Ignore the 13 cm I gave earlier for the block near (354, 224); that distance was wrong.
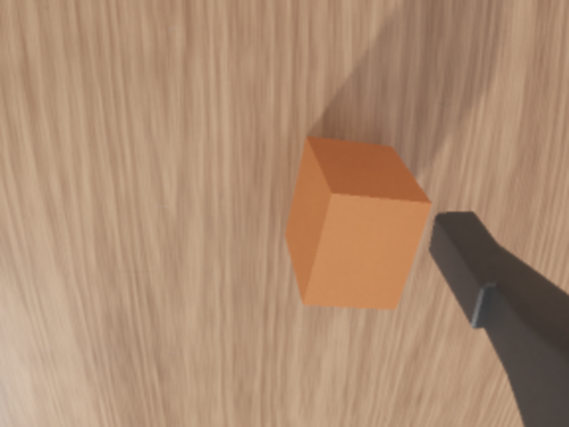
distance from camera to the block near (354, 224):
16.3 cm
